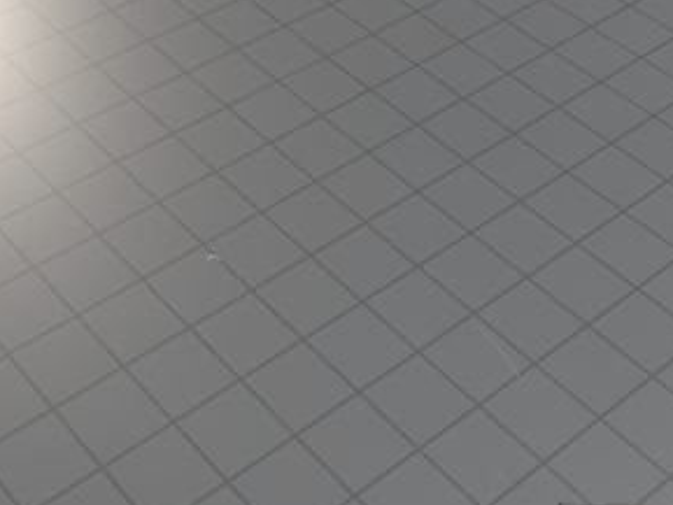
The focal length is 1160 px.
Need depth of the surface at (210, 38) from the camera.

248 millimetres

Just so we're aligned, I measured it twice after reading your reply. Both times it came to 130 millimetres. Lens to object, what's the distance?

130 millimetres

